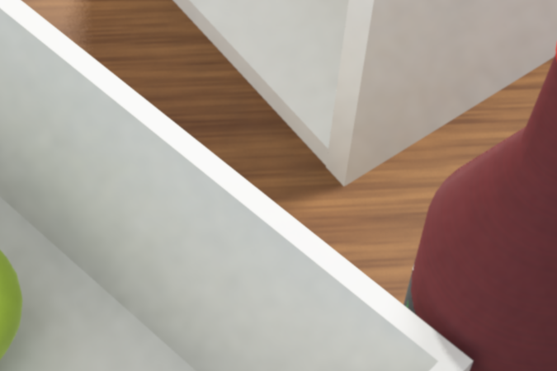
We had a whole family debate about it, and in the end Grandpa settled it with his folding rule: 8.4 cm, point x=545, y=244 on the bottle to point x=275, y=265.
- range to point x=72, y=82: 39.1 cm
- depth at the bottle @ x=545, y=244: 31.4 cm
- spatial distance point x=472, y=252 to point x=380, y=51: 14.5 cm
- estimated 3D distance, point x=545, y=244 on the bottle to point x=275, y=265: 8.4 cm
